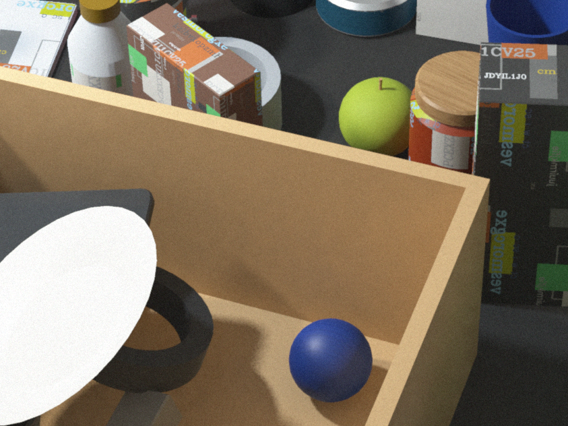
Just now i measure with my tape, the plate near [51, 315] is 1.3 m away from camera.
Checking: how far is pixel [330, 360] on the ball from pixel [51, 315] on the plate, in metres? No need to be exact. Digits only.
0.2
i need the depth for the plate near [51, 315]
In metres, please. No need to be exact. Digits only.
1.3
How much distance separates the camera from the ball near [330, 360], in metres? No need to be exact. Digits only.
1.3
